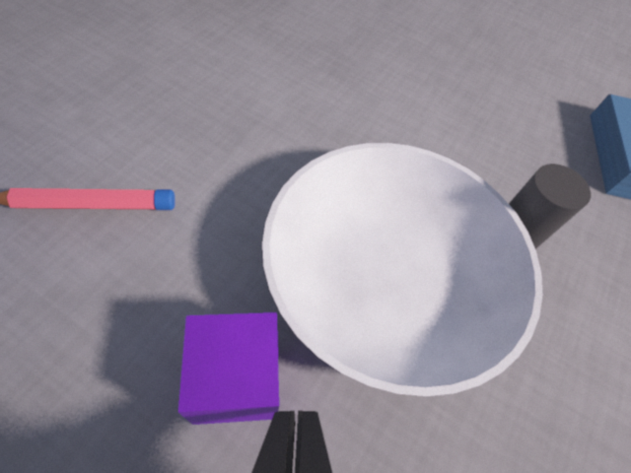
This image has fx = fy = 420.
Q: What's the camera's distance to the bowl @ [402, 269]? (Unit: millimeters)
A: That's 207mm.
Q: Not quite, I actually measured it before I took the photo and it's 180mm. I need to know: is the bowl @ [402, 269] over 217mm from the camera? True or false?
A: false
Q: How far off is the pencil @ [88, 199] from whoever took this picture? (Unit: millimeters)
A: Depth: 176mm.
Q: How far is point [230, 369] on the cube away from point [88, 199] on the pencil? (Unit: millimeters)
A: I get 101mm.
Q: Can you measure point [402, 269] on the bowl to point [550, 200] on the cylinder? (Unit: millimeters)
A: Straight line: 63mm.
